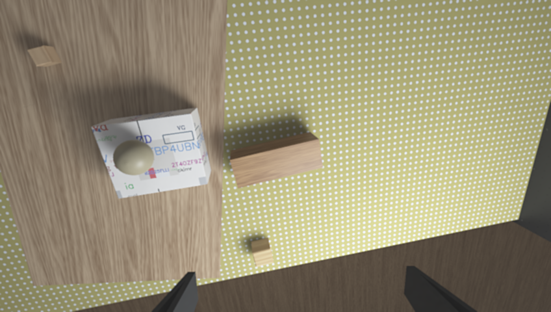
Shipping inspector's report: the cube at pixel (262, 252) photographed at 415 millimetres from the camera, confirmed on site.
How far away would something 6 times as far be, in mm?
2490 millimetres
